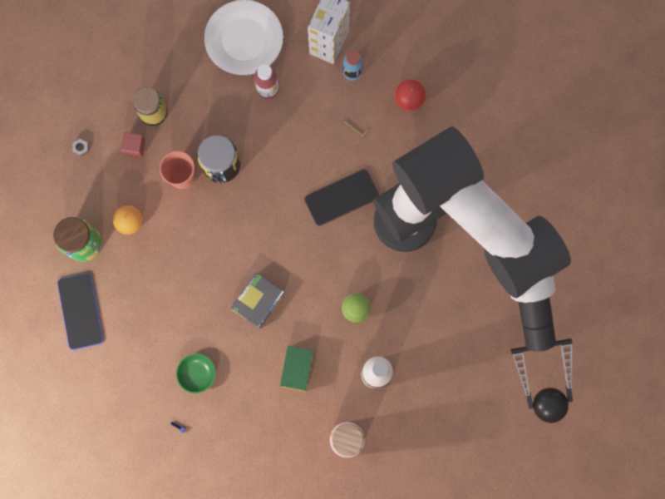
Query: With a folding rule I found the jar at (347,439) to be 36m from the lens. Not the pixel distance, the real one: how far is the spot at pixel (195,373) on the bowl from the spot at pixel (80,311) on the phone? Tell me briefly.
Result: Roughly 0.29m in a straight line.
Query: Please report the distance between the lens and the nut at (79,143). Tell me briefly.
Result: That's 2.3m.
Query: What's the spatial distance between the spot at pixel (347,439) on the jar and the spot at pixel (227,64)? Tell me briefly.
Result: Around 0.88m.
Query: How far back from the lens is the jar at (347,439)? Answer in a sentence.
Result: Roughly 2.08m. The 36m figure must have the wrong number or unit.
